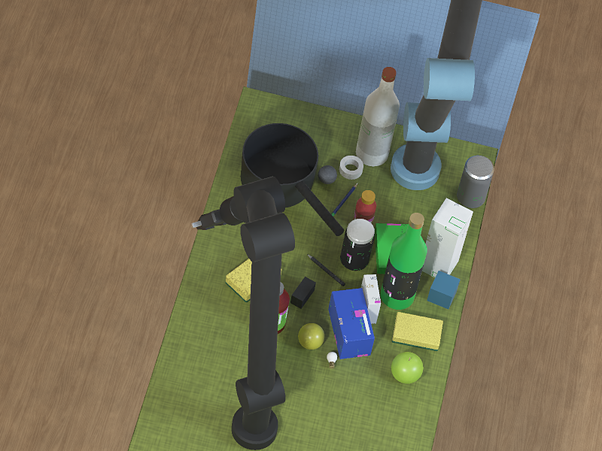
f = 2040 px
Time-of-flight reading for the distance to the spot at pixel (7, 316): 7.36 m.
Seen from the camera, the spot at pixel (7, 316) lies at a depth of 7.36 m.
